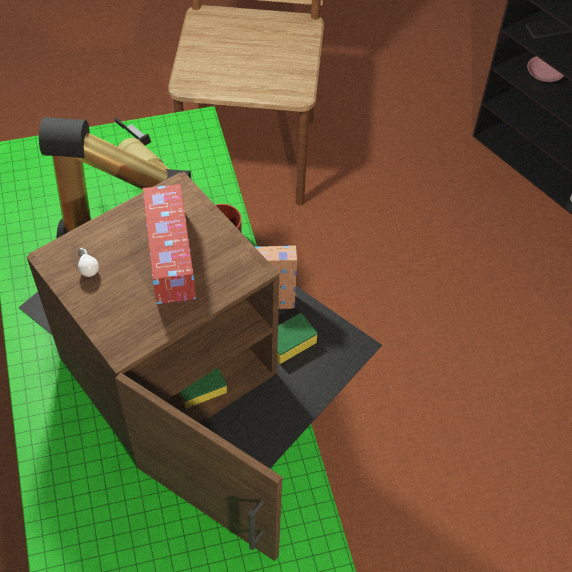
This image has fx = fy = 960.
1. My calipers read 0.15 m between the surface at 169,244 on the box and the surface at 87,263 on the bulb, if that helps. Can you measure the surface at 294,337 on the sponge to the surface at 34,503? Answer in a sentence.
The segment joining the surface at 294,337 on the sponge and the surface at 34,503 has a length of 0.61 m.
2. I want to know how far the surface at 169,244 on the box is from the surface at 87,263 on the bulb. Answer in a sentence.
Measured point to point, the surface at 169,244 on the box and the surface at 87,263 on the bulb are 0.15 m apart.
